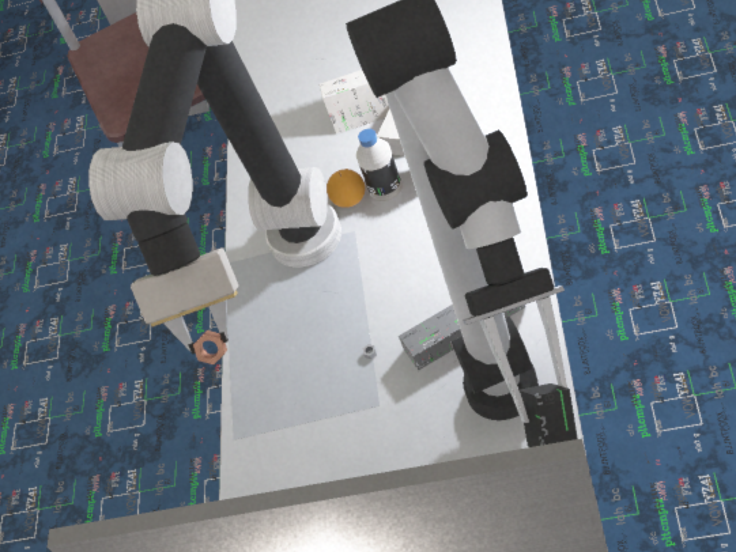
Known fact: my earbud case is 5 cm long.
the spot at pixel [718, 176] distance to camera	309 cm
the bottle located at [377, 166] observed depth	209 cm
